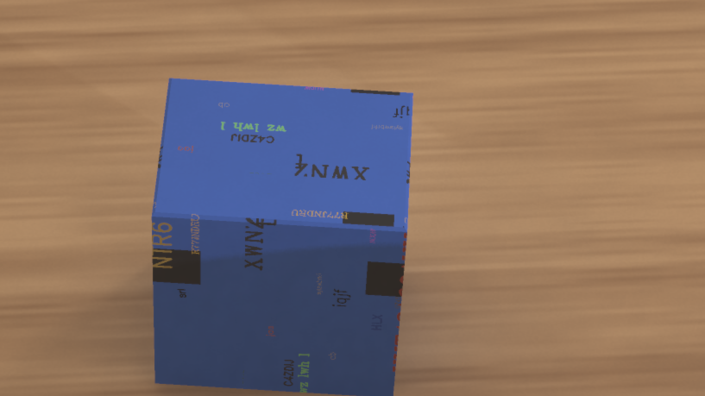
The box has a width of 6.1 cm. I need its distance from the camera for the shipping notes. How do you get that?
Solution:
True size = 6.1 cm (given)
Opposite edges: (151, 230), (406, 245)
Size in the image = √((406 - 151)² + (245 - 230)²) = 255 px
Focal length ≈ 2720 px
Depth = focal length × true size / size in the image = 2720 × 6.1 / 255 = 65.1 cm
